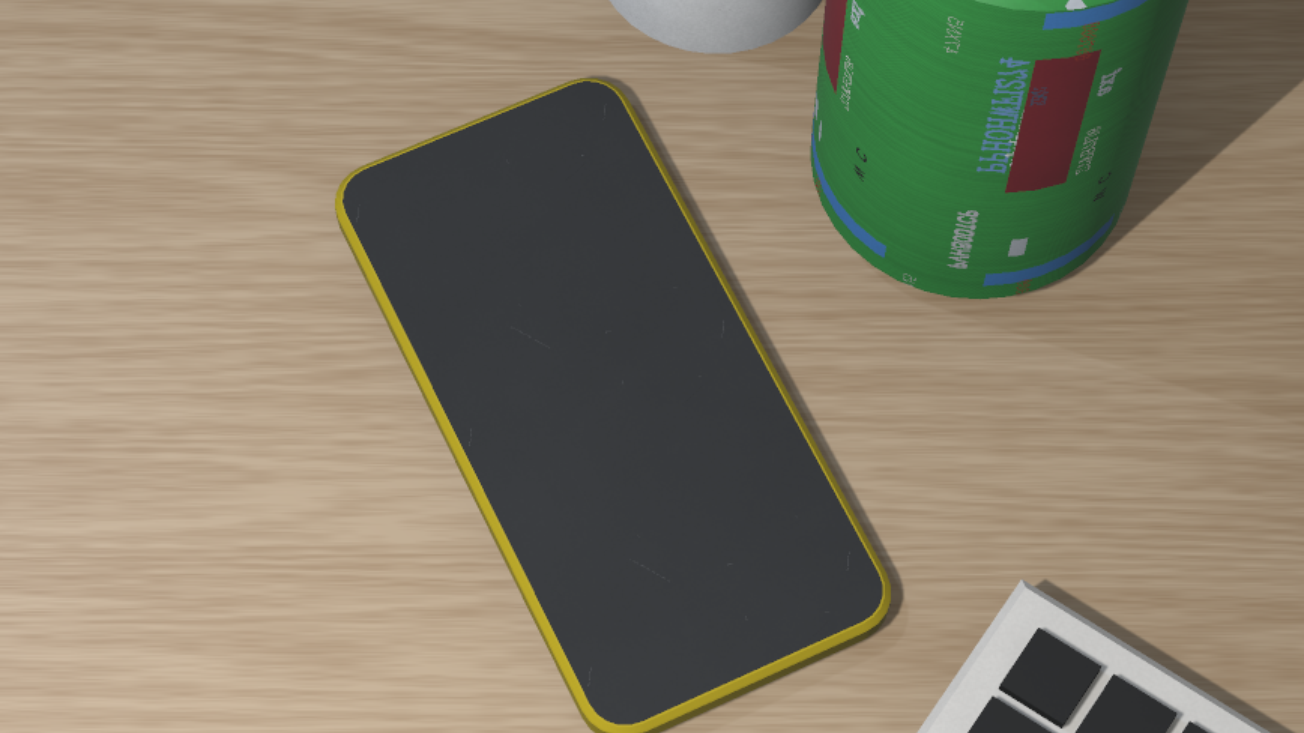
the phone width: 7.5 cm
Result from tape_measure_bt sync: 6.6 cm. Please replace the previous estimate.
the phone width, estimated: 6.6 cm
